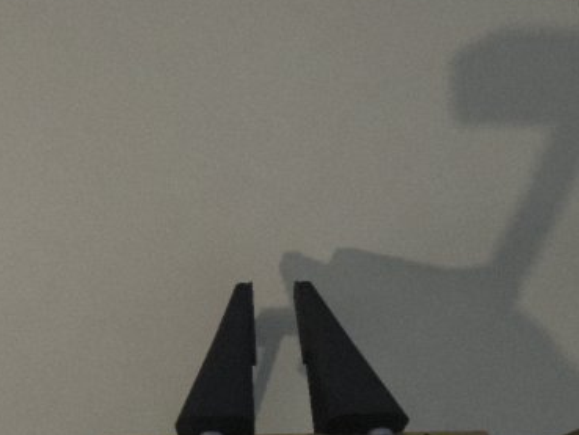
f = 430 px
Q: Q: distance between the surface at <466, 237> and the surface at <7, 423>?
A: 19.6 cm
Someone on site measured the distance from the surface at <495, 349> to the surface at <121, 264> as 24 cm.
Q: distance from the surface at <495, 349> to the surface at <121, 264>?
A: 24 cm
